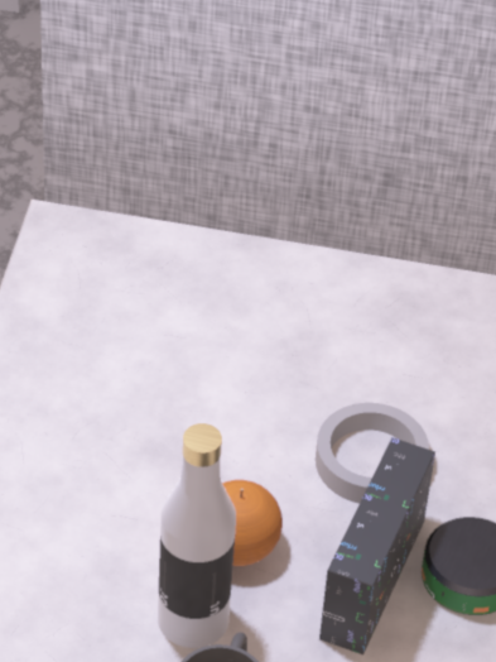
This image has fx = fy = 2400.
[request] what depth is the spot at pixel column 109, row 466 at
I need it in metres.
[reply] approx. 2.1 m
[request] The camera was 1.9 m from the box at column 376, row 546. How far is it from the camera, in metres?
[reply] 1.9 m
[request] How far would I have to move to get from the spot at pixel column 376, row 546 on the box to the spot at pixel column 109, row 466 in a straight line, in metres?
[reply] approx. 0.3 m
